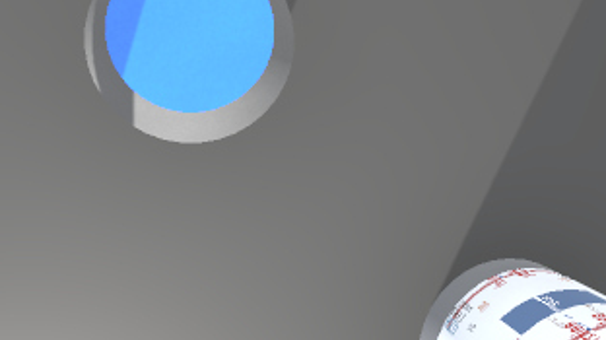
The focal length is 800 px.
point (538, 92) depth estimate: 25.2 centimetres
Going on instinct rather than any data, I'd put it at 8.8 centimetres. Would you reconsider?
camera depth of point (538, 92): 25.2 centimetres
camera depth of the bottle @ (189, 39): 14.4 centimetres
